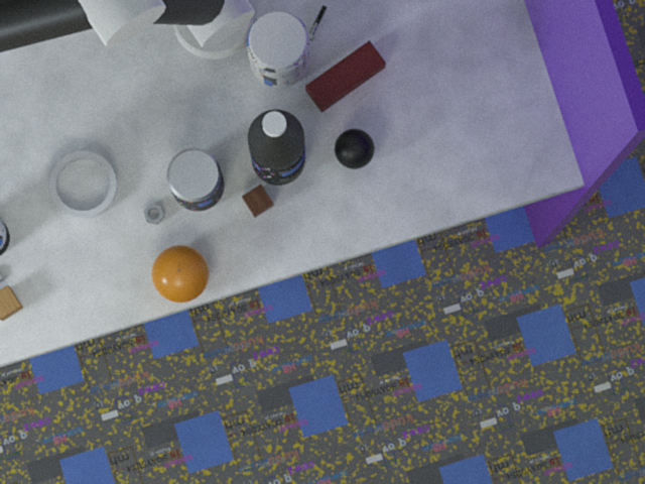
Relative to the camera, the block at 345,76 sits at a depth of 3.13 metres.
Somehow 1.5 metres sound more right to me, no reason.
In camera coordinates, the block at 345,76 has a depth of 3.13 metres.
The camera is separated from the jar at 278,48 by 3.04 metres.
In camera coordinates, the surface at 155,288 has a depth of 3.09 metres.
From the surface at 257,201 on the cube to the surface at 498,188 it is 0.34 metres.
